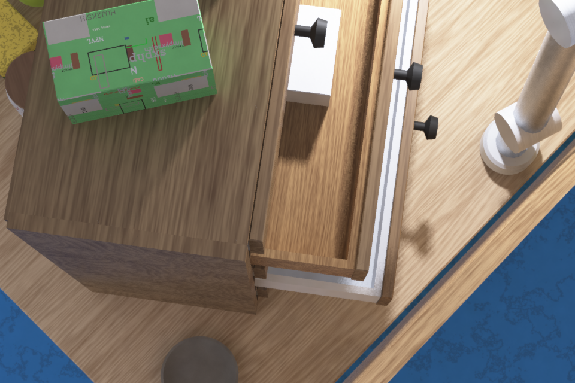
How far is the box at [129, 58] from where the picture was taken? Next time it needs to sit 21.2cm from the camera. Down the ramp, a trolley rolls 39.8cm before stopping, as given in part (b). About 97.4cm
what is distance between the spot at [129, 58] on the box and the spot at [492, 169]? About 65.9cm
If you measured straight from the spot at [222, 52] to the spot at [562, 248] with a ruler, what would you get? About 141cm
